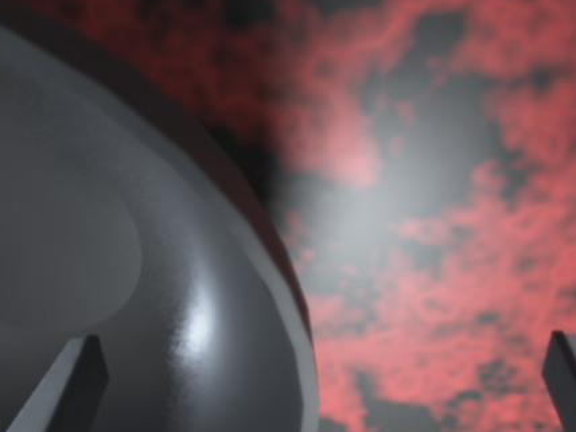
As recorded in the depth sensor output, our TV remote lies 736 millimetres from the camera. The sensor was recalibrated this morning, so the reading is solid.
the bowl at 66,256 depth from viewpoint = 169 millimetres
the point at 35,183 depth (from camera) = 157 millimetres
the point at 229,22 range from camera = 137 millimetres
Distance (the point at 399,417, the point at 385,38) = 120 millimetres
